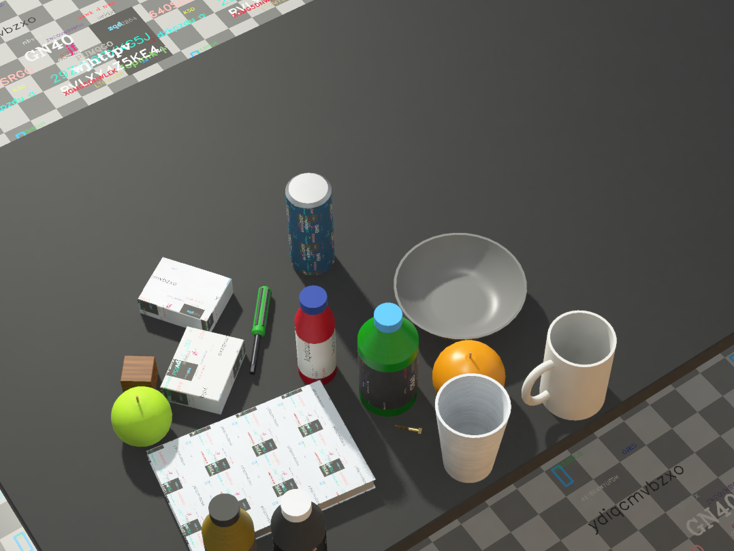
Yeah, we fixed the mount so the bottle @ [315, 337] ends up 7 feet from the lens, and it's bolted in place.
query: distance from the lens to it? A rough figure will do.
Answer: The bottle @ [315, 337] sits 7 feet from the camera.
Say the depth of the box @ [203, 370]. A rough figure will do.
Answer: The camera is separated from the box @ [203, 370] by 7 feet.
